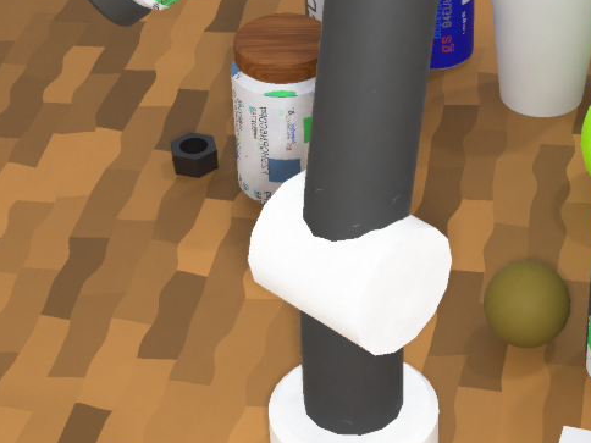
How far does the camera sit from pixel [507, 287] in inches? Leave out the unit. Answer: 34.7
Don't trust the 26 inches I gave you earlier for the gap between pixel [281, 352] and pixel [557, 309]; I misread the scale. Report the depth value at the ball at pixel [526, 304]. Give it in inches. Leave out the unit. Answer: 34.5
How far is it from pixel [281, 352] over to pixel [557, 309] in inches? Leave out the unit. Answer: 5.7
